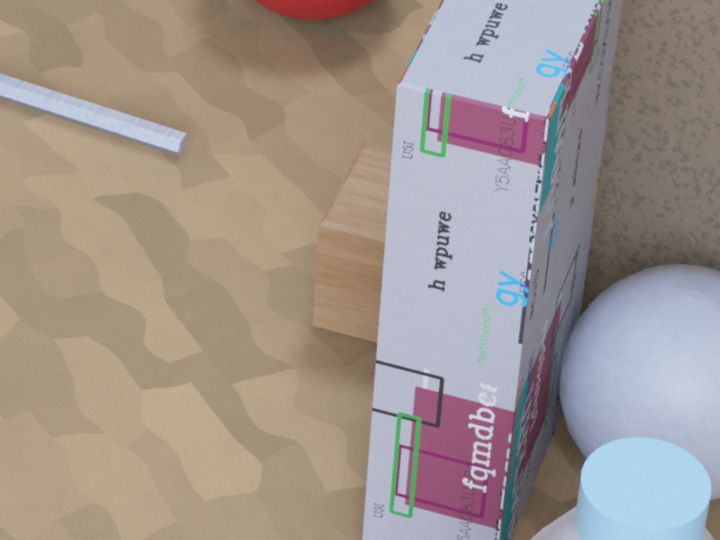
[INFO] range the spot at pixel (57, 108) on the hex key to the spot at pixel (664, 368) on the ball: 25 cm
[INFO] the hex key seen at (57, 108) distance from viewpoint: 97.3 cm
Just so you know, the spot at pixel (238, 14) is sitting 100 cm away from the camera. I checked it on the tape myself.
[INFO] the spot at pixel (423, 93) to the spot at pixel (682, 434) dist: 13.7 cm
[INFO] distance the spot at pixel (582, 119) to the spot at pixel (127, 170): 21.6 cm
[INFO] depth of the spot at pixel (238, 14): 100 cm
